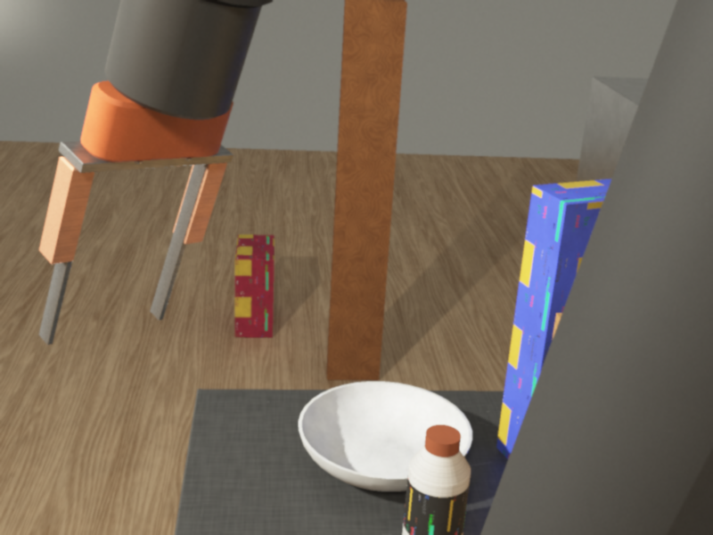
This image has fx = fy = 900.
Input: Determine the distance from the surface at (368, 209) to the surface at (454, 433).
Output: Somewhere around 191.2cm.
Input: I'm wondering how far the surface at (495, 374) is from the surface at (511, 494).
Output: Approximately 275.6cm.
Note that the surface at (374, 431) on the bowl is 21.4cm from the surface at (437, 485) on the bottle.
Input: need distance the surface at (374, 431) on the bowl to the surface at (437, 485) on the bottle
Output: No need to estimate: it's 21.4cm.
